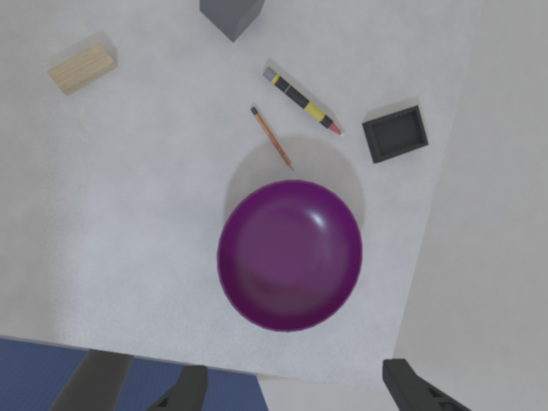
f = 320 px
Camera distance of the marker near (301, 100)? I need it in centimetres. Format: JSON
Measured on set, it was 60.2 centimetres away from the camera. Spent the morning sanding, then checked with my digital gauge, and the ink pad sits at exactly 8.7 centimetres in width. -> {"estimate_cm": 60.2}
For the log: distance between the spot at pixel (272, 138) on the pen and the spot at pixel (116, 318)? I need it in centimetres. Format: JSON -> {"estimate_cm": 42.2}
